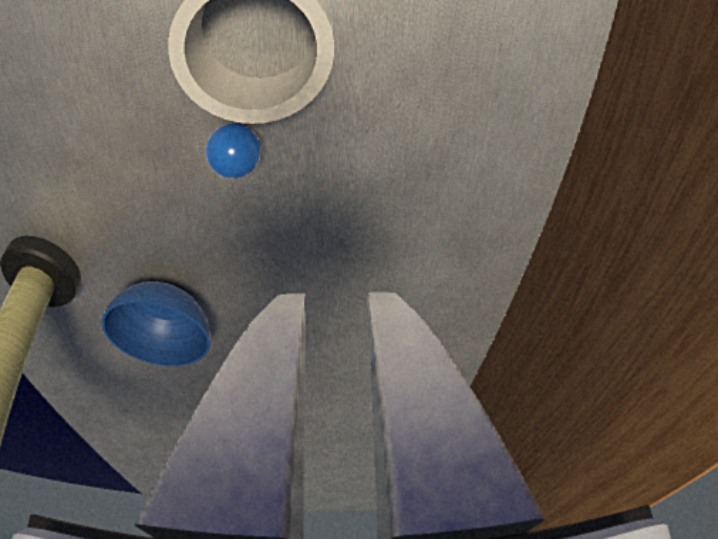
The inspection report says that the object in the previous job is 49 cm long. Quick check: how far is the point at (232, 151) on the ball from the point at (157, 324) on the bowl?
About 26 cm.

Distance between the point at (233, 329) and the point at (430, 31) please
About 36 cm.

